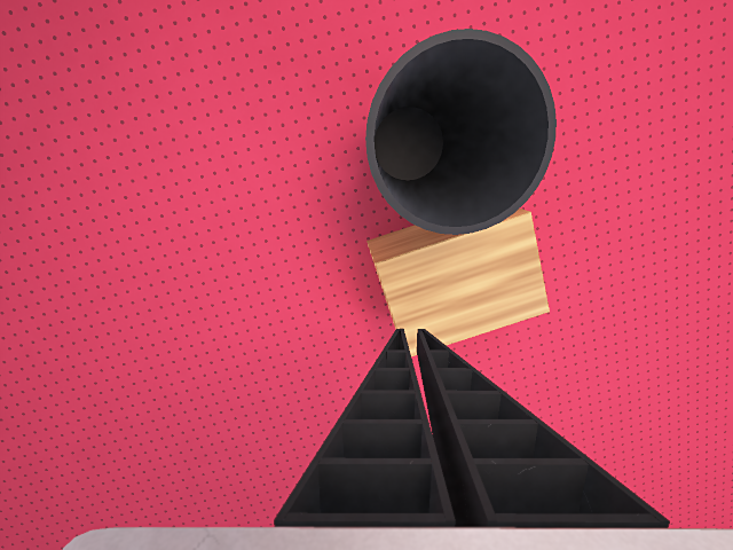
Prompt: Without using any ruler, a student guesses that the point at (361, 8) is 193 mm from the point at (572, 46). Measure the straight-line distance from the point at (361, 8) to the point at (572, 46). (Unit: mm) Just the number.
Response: 128

